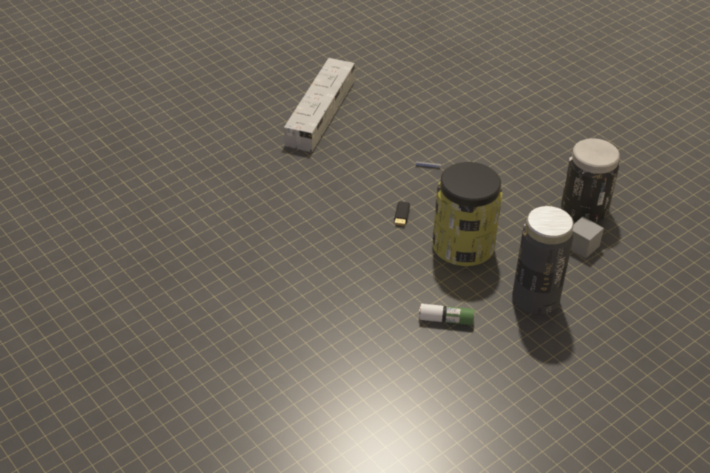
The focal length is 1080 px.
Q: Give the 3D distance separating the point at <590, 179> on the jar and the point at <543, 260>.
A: Roughly 0.21 m in a straight line.
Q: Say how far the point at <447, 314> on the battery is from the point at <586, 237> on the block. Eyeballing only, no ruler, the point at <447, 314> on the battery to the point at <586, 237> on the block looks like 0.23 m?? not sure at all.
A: They're about 0.24 m apart.
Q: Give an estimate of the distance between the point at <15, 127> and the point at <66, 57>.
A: It's about 0.21 m.
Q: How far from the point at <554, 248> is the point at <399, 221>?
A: About 0.28 m, straight-line.
